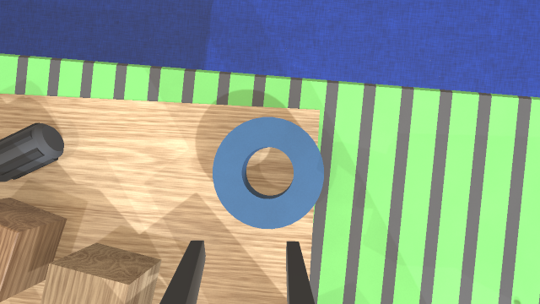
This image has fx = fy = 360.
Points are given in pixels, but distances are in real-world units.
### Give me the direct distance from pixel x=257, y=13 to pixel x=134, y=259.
903 millimeters

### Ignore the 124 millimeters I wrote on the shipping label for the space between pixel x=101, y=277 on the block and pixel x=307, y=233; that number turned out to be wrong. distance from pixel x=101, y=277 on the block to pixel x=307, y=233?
125 millimeters

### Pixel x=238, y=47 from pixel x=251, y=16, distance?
95 millimeters

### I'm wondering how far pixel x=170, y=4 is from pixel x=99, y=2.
213 millimeters

